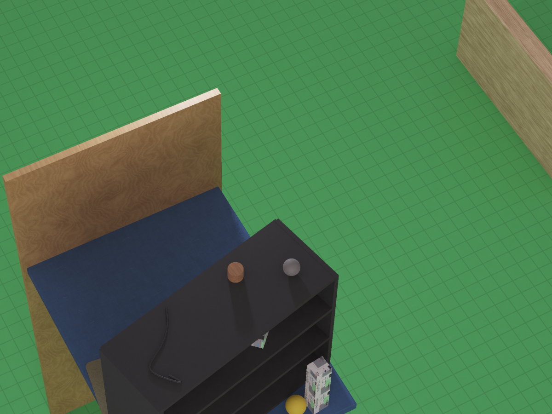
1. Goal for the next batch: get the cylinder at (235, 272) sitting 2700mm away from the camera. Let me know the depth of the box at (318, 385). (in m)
roughly 3.88 m
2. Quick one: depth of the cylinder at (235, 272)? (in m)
roughly 3.69 m
